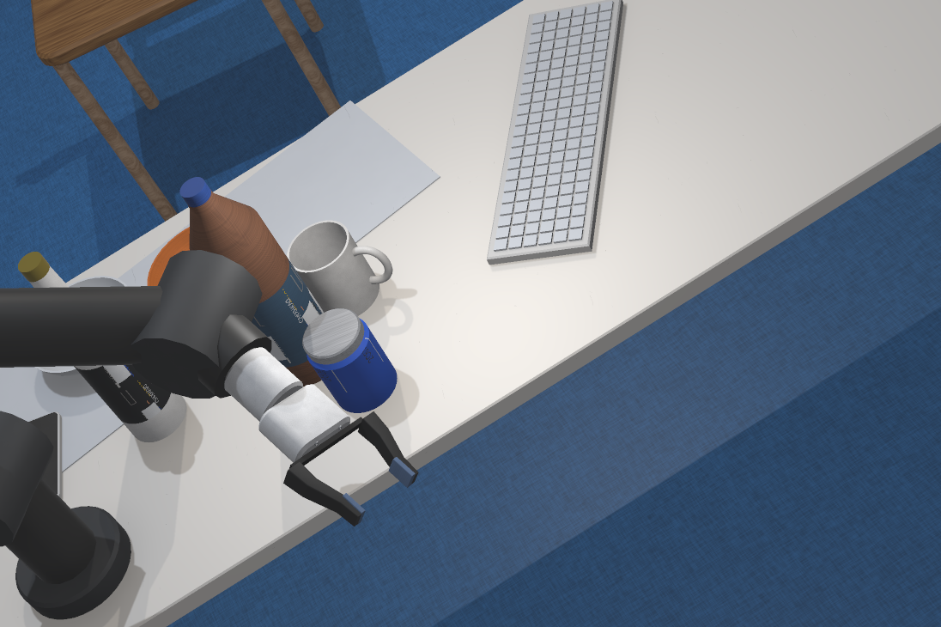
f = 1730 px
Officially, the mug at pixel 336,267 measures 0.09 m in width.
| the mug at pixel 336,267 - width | 0.09 m |
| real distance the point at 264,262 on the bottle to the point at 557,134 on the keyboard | 0.47 m |
